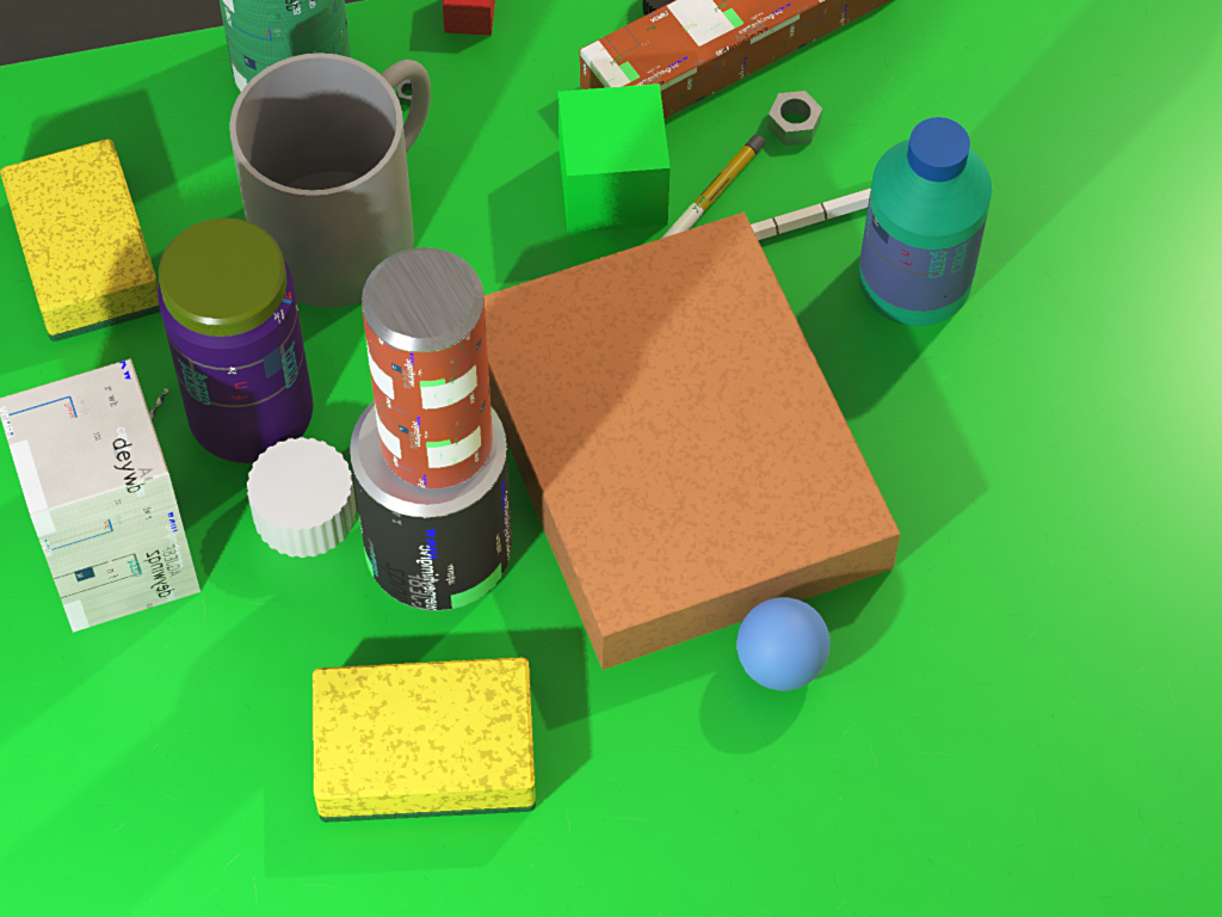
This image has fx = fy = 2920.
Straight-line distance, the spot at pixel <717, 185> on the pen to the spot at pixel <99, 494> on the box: 0.4 metres.
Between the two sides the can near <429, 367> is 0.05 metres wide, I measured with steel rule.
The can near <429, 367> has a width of 0.05 metres.
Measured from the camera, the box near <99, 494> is 1.3 metres away.
